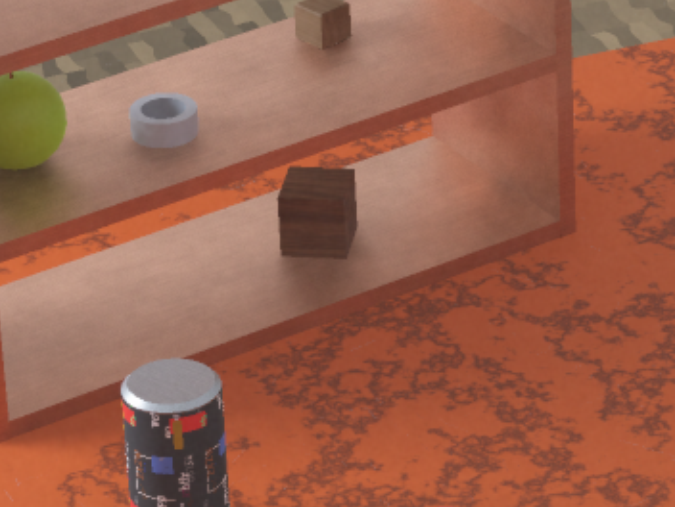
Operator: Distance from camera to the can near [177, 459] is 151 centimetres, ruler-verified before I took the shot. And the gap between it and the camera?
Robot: 151 centimetres
